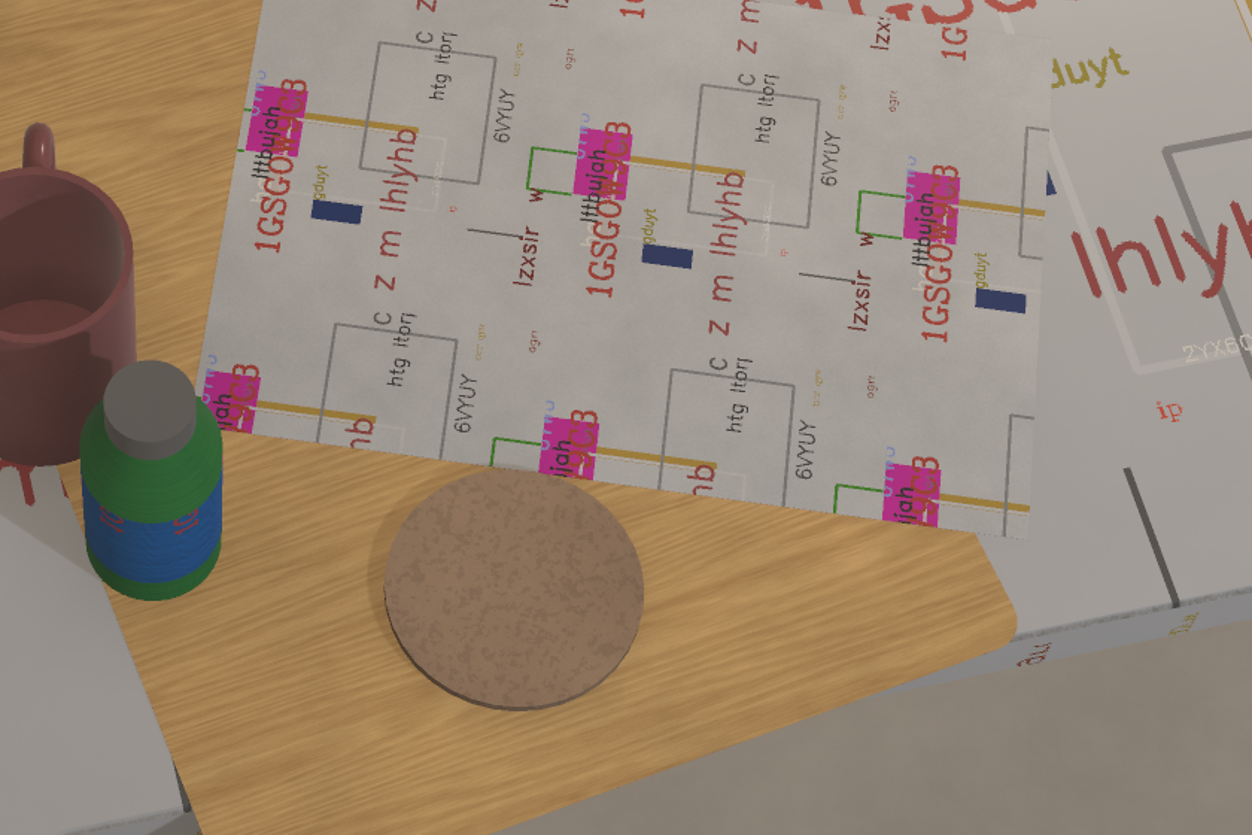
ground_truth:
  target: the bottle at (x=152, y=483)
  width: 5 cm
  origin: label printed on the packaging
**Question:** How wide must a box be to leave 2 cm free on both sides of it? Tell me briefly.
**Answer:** Going by the figure you gave, it's 9 cm.

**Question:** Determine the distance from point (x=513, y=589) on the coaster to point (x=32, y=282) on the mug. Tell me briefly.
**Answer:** 22 cm

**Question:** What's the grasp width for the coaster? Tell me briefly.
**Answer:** 10 cm wide.

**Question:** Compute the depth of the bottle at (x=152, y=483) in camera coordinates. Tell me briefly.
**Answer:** 135 cm from the camera.

